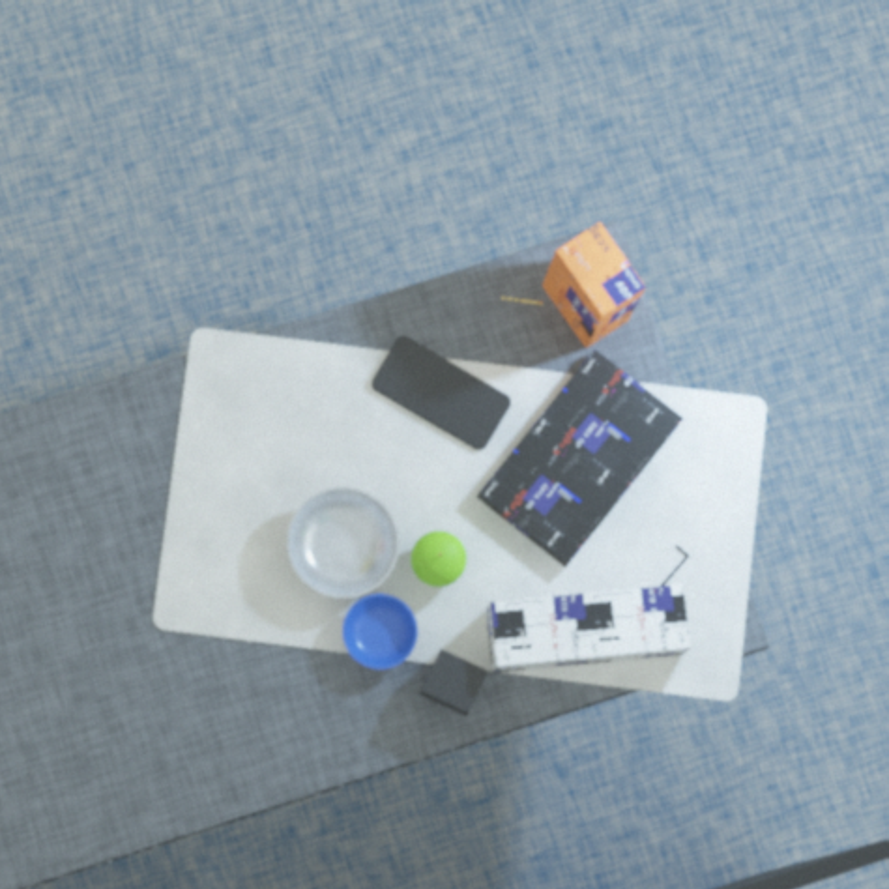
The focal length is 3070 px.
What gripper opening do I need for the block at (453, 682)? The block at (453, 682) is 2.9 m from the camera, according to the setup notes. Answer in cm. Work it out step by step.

Distance = 290.0 cm (given)
Edge pixels: (431, 672), (475, 692)
Size in the image = √((475 − 431)² + (692 − 672)²) = 48 px
Physical size = distance × size in the image / focal length = 290.0 × 48 / 3070 = 4.5 cm
